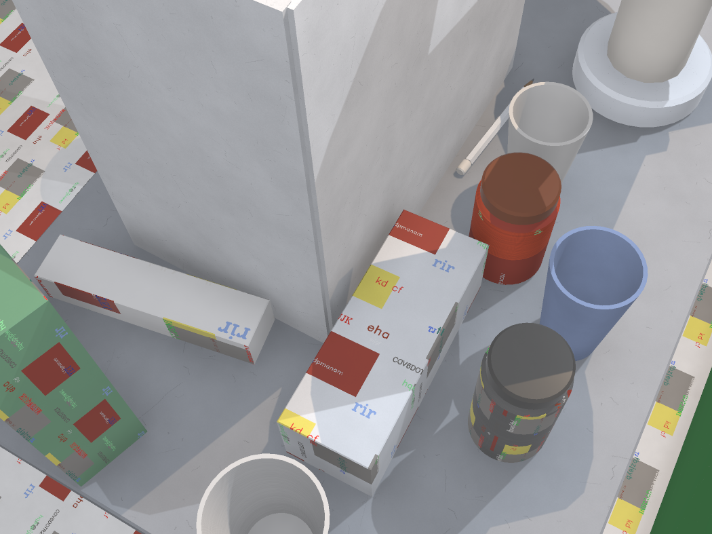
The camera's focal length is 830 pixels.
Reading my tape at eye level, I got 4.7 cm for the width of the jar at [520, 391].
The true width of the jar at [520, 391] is 4.7 cm.
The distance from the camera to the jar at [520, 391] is 42.7 cm.
